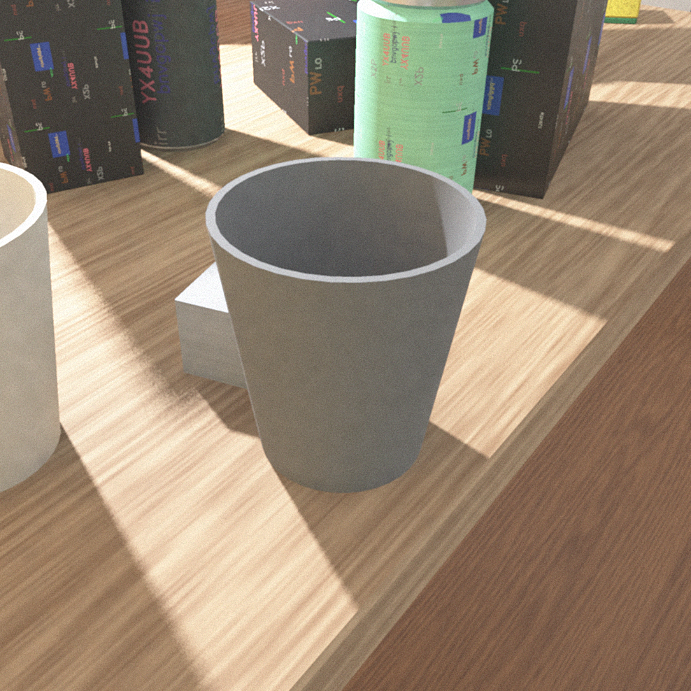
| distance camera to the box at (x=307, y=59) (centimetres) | 54 |
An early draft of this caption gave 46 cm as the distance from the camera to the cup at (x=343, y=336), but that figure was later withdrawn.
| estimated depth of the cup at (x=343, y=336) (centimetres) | 24 |
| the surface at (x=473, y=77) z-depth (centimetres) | 41 |
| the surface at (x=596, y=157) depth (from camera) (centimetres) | 55 |
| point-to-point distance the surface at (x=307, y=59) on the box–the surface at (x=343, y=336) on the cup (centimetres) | 36 |
